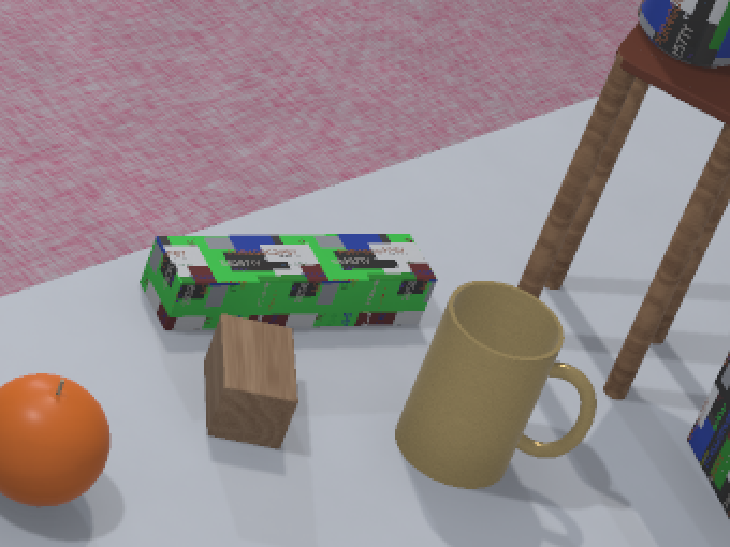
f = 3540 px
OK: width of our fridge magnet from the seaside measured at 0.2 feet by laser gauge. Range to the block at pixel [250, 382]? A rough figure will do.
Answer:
7 feet.
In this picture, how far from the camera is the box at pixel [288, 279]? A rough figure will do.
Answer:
7 feet.
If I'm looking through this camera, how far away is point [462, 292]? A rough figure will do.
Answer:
7 feet.
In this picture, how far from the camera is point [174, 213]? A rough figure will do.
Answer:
12 feet.
